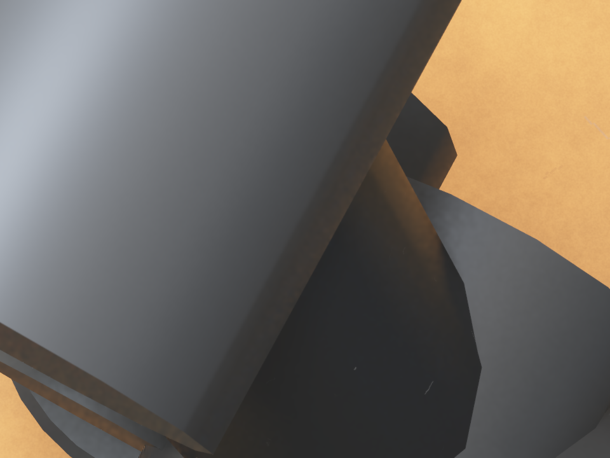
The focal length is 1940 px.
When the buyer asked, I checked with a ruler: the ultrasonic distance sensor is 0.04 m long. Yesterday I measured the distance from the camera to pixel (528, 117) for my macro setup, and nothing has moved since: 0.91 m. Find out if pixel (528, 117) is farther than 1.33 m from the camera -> no
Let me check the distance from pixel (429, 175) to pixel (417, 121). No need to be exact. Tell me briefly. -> The Euclidean distance from pixel (429, 175) to pixel (417, 121) measures 0.03 m.
